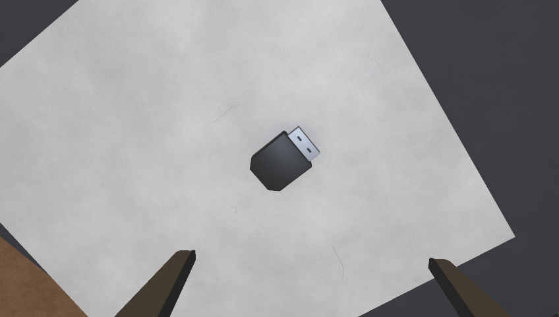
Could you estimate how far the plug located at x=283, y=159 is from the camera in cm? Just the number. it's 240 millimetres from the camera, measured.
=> 24
